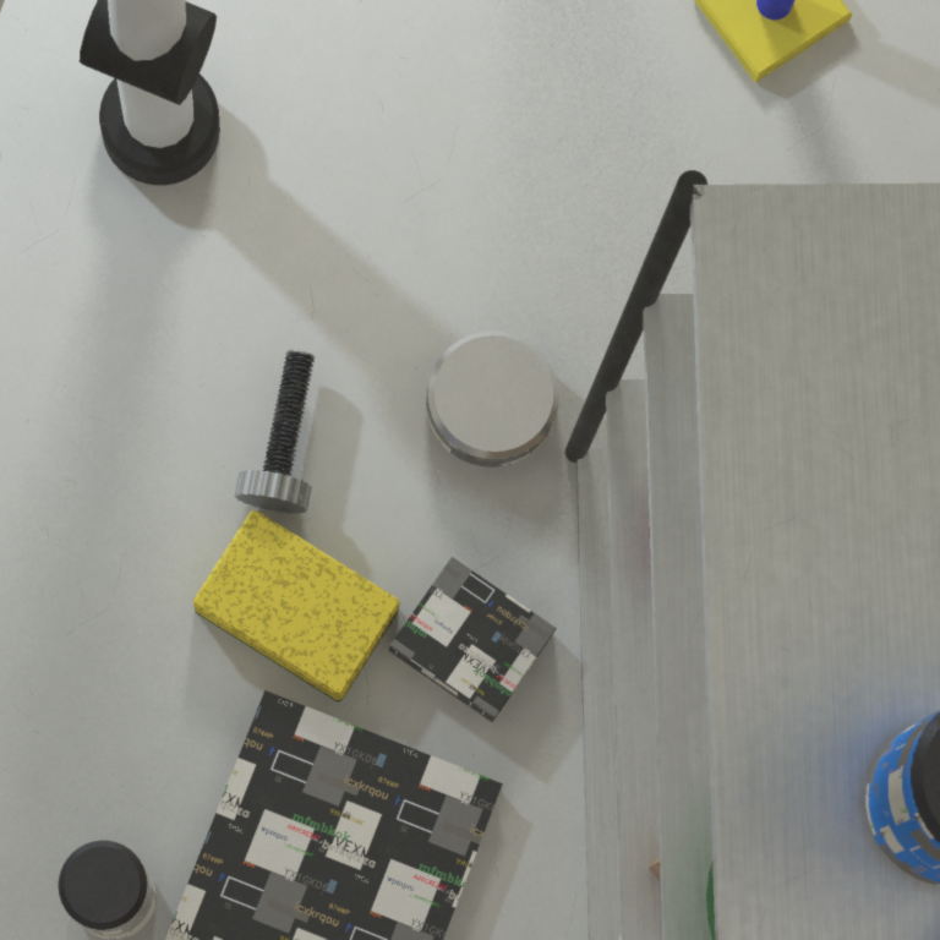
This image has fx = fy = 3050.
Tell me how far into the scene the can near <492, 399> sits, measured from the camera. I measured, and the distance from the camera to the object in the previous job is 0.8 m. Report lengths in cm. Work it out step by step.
Real size ~ 8.4 cm
Edges: (429, 383), (554, 414)
Size in pixels = sqrt((554 - 429)**2 + (414 - 383)**2) = 129 px
Distance from the camera = focal length * real size / size in pixels = 3050 * 8.4 / 129 = 198.6 cm
